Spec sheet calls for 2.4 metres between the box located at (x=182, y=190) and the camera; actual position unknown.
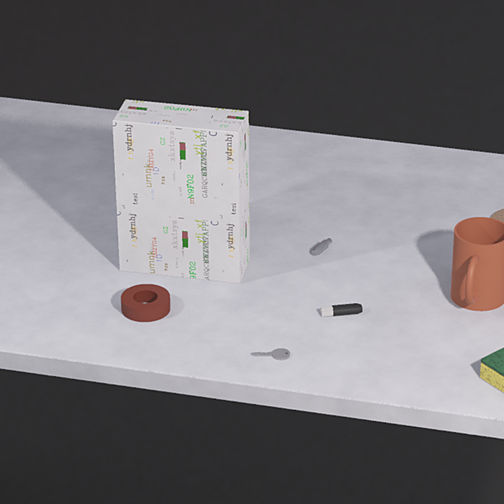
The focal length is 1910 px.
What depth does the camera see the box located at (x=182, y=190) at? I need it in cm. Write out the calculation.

Real size ≈ 17.4 cm
Endpoints: (116, 191), (248, 190)
Size in pixels = √((248 - 116)² + (191 - 190)²) = 132 px
Depth = focal length · real size / size in pixels = 1910 · 17.4 / 132 = 251.8 cm
